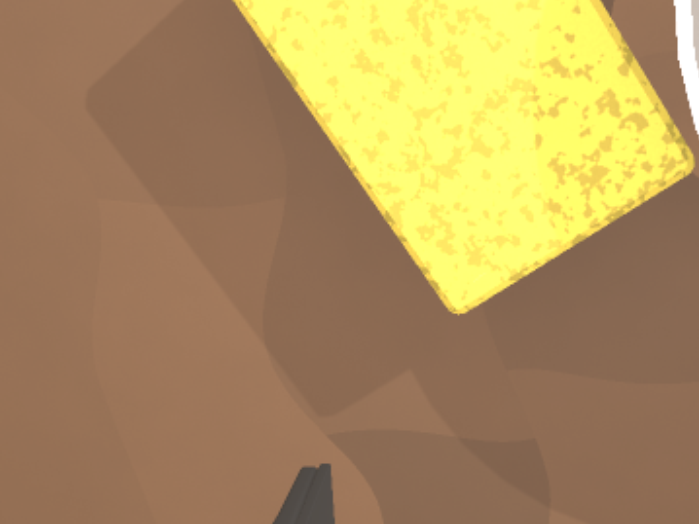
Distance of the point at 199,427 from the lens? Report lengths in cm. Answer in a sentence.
Its depth is about 28.8 centimeters.
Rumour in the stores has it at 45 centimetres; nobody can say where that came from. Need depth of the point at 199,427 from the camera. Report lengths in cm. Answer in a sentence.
The depth is 28.8 centimeters.
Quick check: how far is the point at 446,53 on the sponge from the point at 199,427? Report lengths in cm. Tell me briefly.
~13.8 centimeters
